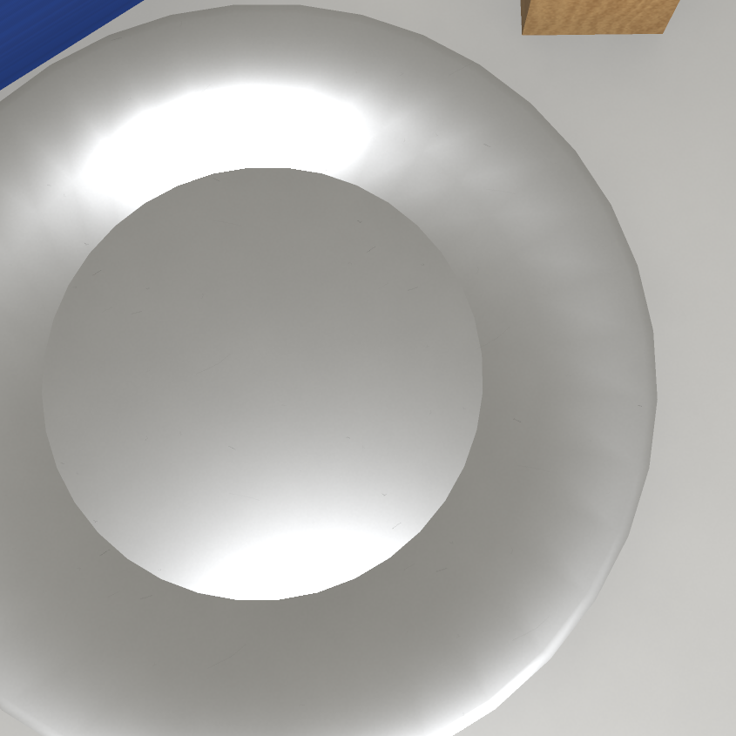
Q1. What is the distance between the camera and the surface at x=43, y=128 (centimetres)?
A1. 32 cm

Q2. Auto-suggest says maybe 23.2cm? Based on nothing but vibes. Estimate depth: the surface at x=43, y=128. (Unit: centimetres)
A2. 32 cm

